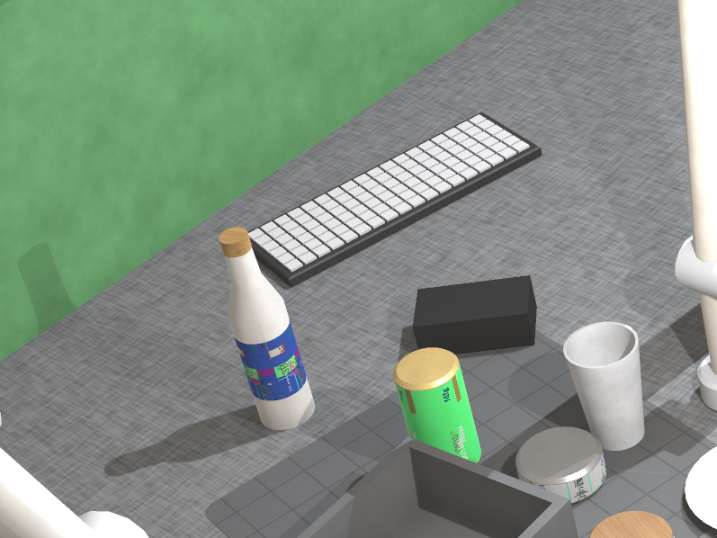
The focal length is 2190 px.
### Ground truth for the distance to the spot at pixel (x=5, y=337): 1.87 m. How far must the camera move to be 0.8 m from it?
It works out to 1.07 m.

